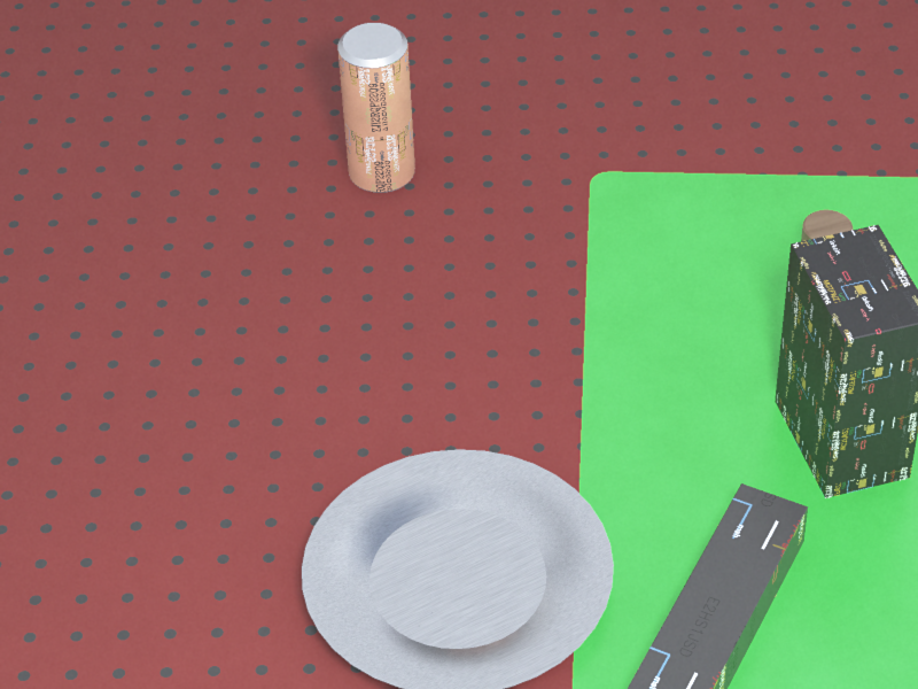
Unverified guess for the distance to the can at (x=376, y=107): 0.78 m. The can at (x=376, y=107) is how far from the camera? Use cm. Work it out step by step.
Actual size: about 5.2 cm
Opposite edges: (343, 109), (411, 105)
Size in pixels = sqrt((411 - 343)^2 + (109 - 105)^2) = 68 px
Focal length: about 2290 px
Distance = focal length * actual size / size in pixels = 2290 * 5.2 / 68 = 175.1 cm
